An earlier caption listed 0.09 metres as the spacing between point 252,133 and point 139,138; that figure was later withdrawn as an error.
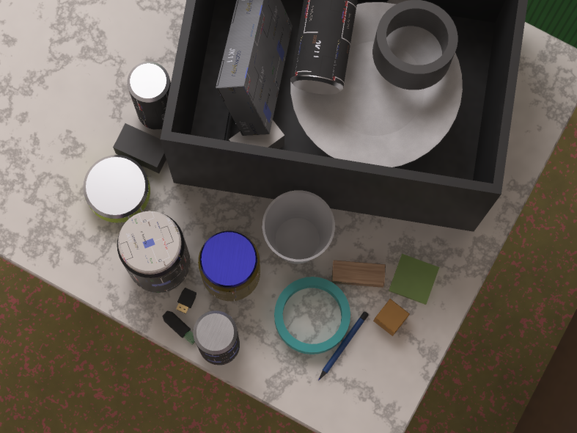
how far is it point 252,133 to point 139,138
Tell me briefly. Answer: That's roughly 0.15 metres.
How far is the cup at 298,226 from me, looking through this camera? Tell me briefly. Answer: Somewhere near 1.79 metres.
